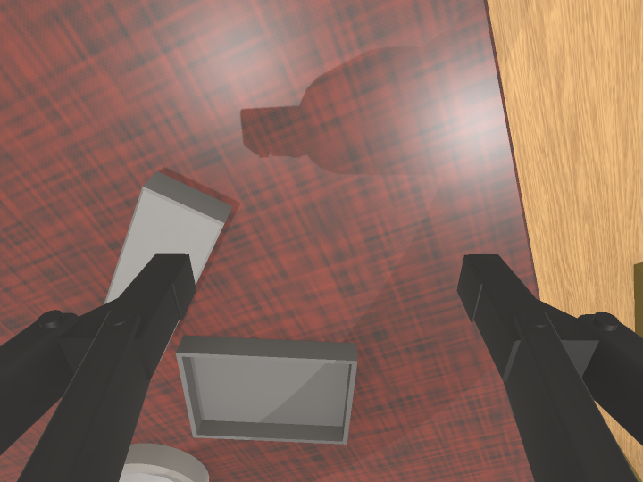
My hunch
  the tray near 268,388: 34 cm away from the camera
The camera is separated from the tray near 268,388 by 28.6 cm.
